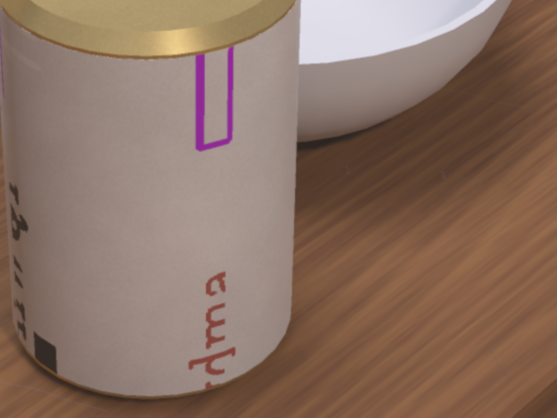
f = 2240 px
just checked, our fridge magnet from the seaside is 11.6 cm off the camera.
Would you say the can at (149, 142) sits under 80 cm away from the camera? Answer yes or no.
Yes.

